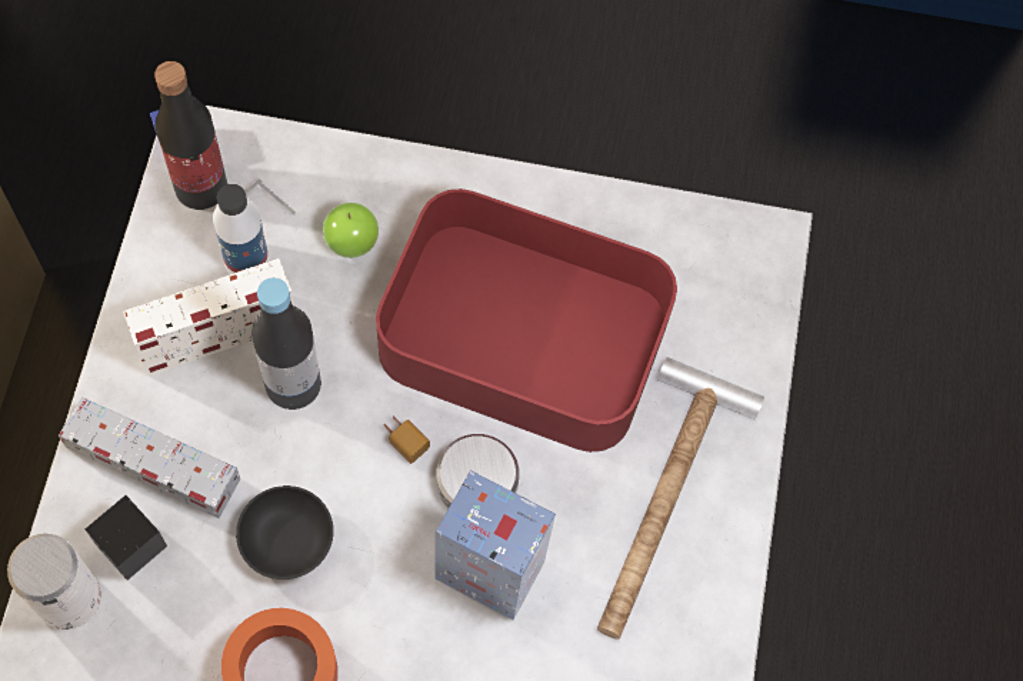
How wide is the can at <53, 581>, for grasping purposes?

The can at <53, 581> has a width of 0.06 metres.

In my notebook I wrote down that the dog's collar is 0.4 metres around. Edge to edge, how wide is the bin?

In reality, the bin is 0.29 metres wide.

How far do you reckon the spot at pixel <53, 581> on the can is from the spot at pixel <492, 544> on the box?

Taking depth into account, the spot at pixel <53, 581> on the can and the spot at pixel <492, 544> on the box are 0.41 metres apart.

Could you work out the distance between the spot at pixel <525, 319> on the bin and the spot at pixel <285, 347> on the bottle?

The Euclidean distance from the spot at pixel <525, 319> on the bin to the spot at pixel <285, 347> on the bottle measures 0.3 metres.

